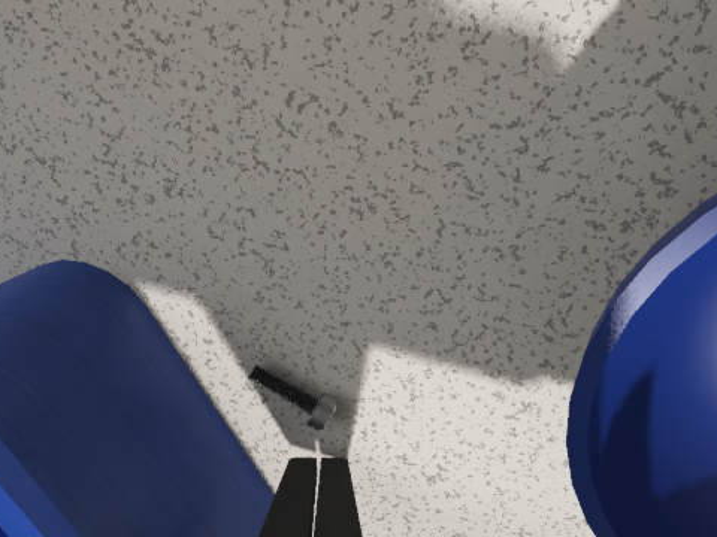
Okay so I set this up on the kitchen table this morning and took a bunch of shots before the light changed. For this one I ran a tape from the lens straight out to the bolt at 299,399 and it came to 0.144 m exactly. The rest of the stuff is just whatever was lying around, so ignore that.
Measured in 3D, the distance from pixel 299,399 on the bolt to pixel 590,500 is 0.061 m.
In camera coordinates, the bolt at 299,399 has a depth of 0.144 m.
